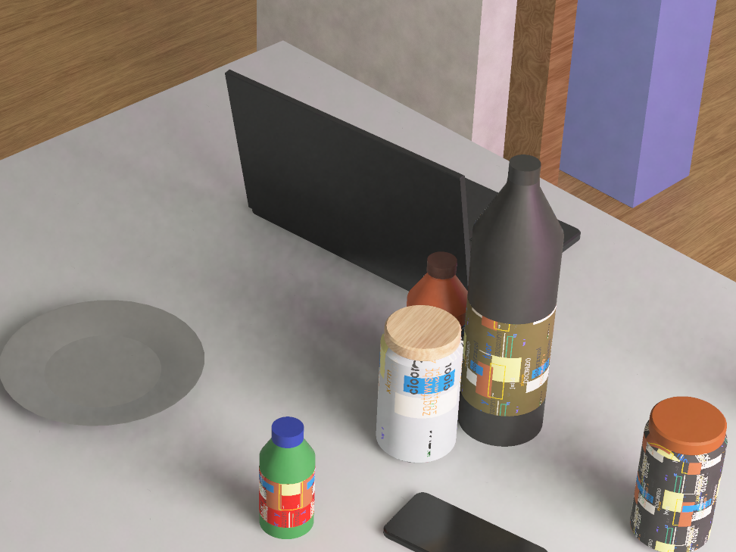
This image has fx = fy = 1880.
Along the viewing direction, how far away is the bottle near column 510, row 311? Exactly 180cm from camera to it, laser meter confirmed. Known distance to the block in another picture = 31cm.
The camera is 180cm from the bottle near column 510, row 311.

